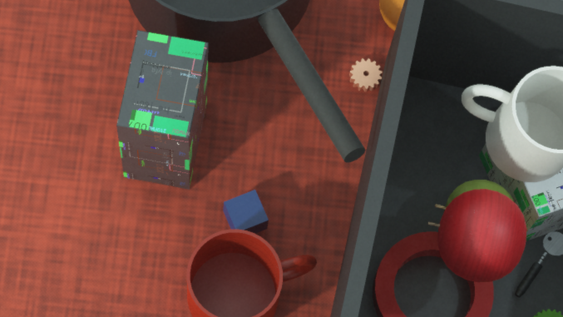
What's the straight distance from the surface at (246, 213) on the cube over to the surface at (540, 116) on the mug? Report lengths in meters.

0.29 m

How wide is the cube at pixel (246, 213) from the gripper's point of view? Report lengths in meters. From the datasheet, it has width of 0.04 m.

0.04 m

